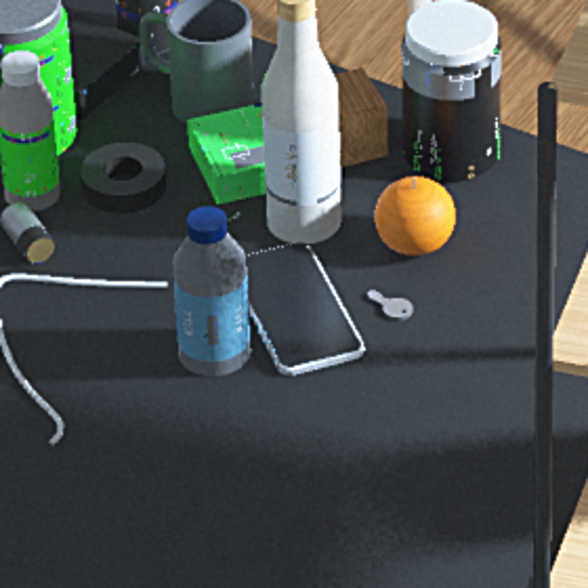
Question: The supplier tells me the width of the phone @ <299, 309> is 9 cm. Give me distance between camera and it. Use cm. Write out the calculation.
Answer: True span = 9.0 cm (as stated)
Edge pixels: (259, 328), (332, 290)
Apparent span = √((332 - 259)² + (328 - 290)²) = 82 px
Focal length ≈ 3760 px
Depth = focal length × true span / apparent span = 3760 × 9.0 / 82 = 412.7 cm
